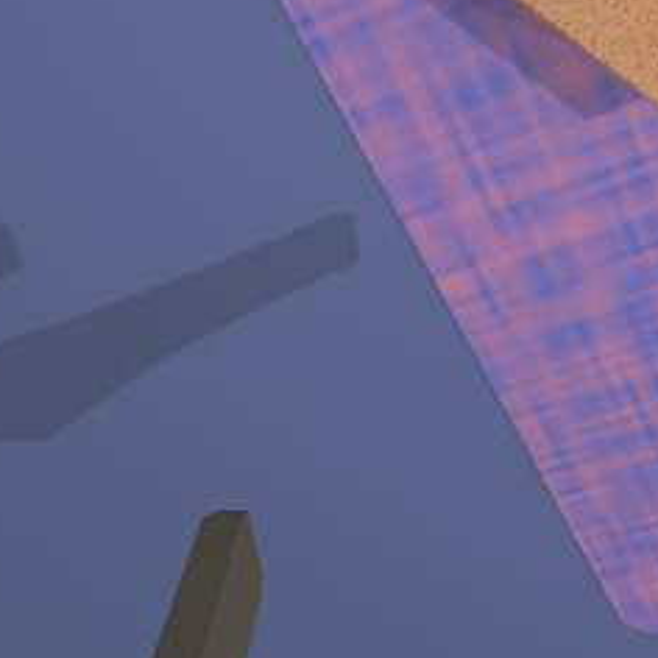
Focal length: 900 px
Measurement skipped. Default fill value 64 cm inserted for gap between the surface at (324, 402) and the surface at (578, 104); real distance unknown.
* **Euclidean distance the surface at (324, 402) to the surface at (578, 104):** 10 cm
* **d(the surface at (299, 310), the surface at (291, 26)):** 6.9 cm
